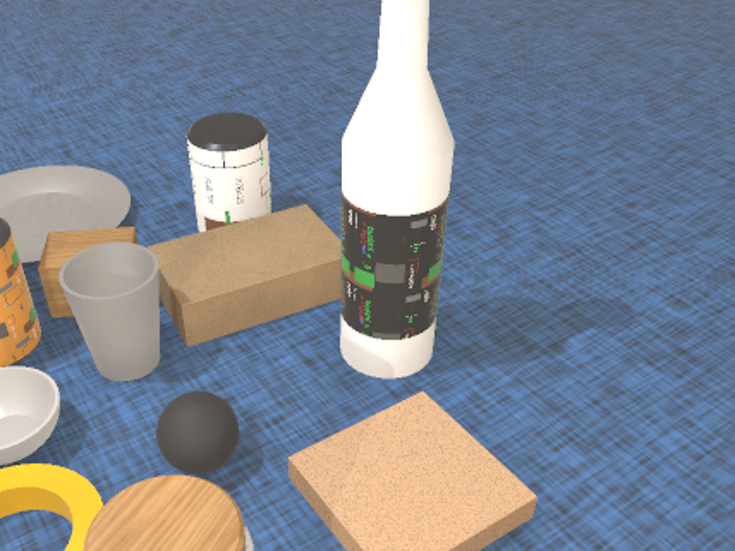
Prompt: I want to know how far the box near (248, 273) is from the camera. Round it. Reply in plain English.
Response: The box near (248, 273) has a depth from the camera of 66 cm.

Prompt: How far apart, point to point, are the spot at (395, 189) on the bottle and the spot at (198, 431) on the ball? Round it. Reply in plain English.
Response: The straight-line distance between the spot at (395, 189) on the bottle and the spot at (198, 431) on the ball is 20 cm.

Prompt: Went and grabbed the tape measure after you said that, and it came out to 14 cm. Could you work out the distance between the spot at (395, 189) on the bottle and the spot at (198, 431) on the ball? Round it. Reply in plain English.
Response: In the real scene, the spot at (395, 189) on the bottle and the spot at (198, 431) on the ball are separated by 14 cm, point to point.

